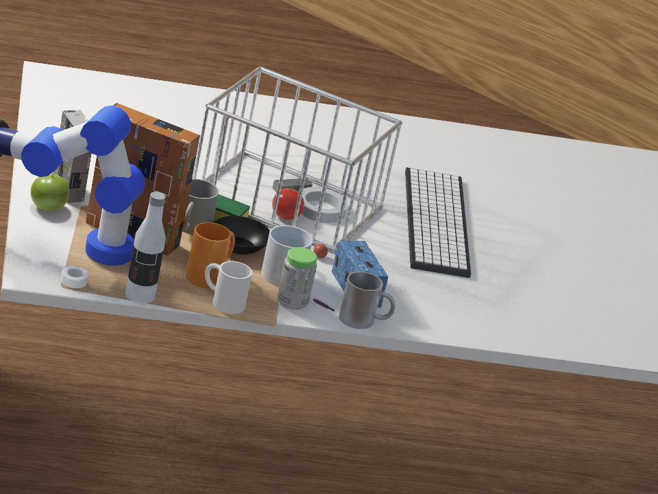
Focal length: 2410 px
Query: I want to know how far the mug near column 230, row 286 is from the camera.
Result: Roughly 480 cm.
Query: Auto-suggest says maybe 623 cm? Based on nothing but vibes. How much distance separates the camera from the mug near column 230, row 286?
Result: Roughly 480 cm.
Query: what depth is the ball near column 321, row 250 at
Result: Roughly 507 cm.
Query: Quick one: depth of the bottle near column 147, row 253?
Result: Roughly 475 cm.
